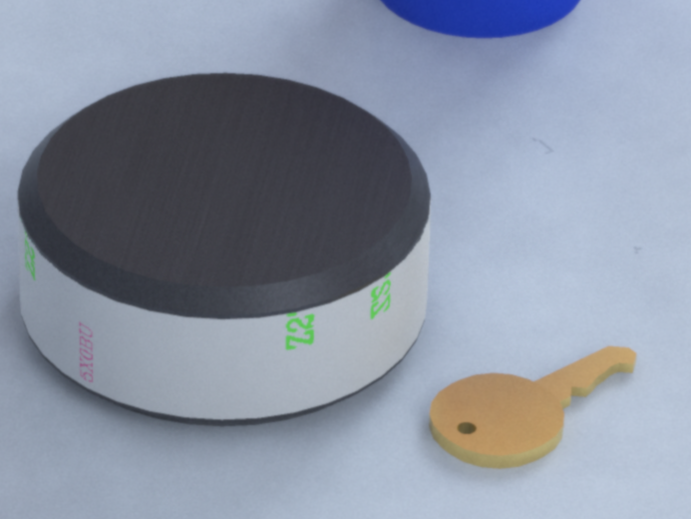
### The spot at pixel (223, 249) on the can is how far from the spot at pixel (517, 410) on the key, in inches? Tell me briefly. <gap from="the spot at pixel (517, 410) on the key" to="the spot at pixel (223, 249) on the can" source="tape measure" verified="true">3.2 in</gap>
3.2 in

